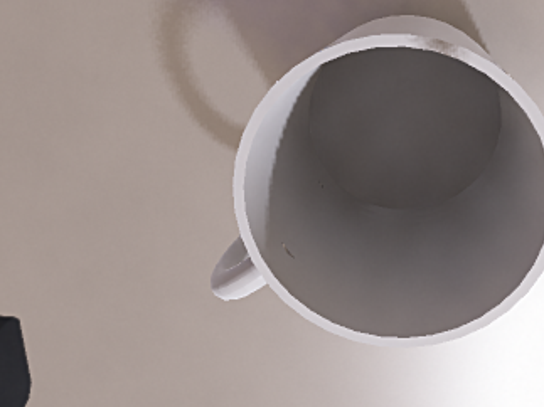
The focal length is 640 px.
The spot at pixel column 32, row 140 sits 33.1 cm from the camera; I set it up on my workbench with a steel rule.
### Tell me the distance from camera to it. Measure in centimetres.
33.1 cm

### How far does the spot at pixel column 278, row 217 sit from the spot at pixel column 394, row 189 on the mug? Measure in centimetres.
9.3 cm

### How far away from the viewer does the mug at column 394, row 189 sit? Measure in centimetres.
29.3 cm

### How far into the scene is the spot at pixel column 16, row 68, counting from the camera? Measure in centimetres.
32 cm

